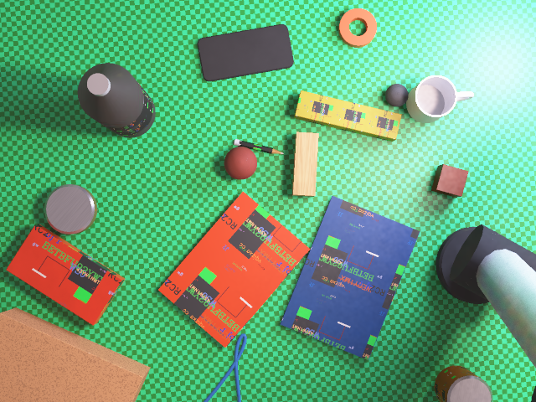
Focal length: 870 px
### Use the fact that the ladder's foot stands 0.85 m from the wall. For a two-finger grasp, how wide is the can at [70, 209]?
It's about 0.09 m across.

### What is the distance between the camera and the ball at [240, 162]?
Approximately 1.46 m.

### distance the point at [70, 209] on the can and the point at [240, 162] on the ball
Approximately 0.3 m.

